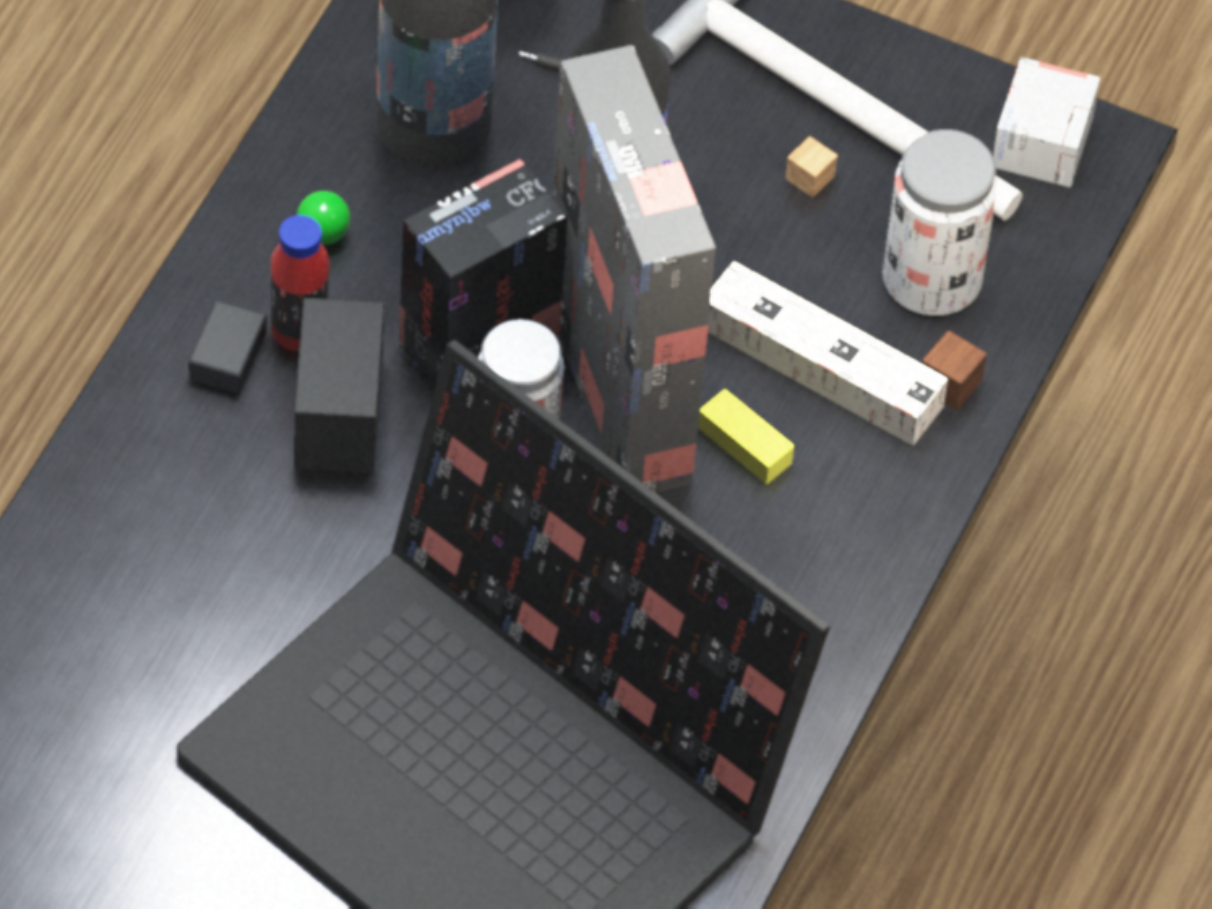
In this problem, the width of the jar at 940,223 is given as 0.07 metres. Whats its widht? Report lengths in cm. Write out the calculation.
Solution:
True size ≈ 7.0 cm (your figure)
Answer: 7.0 cm
